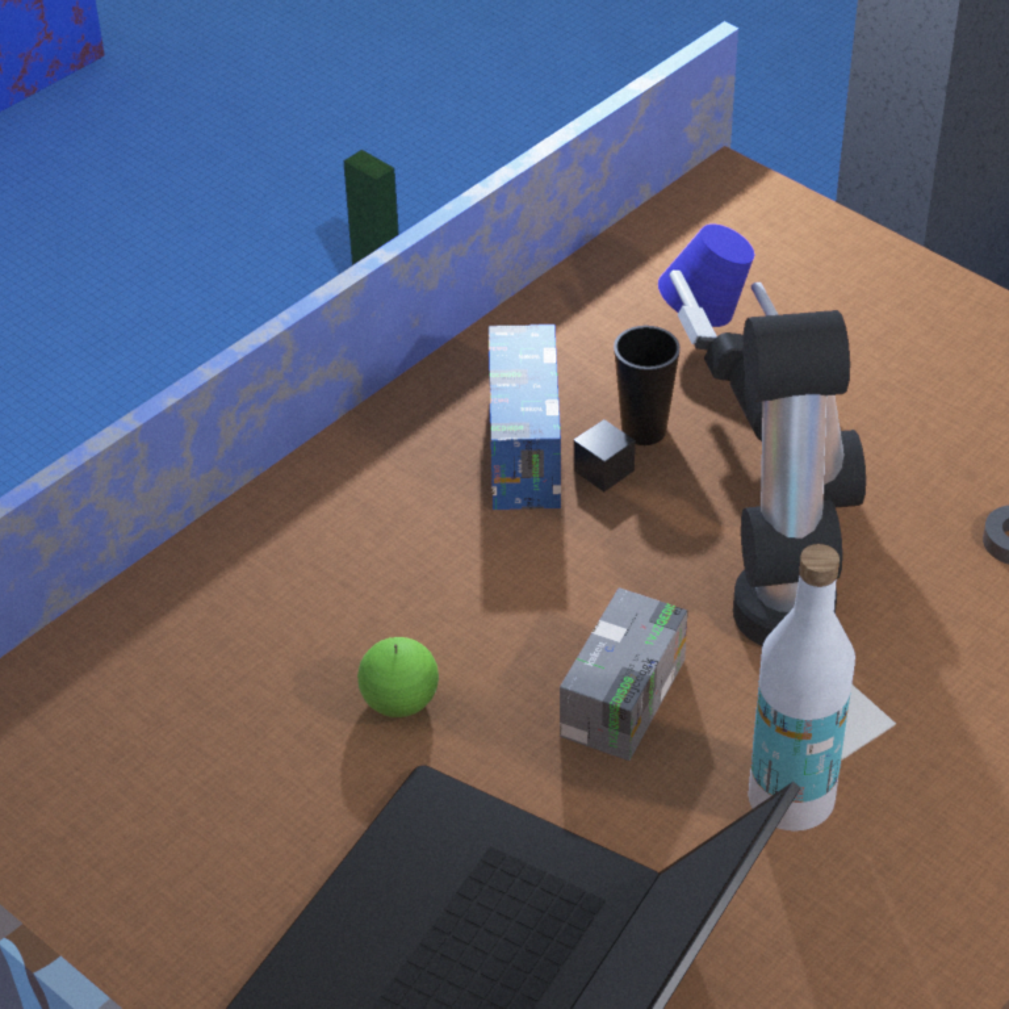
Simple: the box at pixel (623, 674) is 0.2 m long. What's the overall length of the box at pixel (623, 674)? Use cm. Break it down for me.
Real size = 20.0 cm (your figure)
No estimate is needed, so the answer is 20.0 cm.
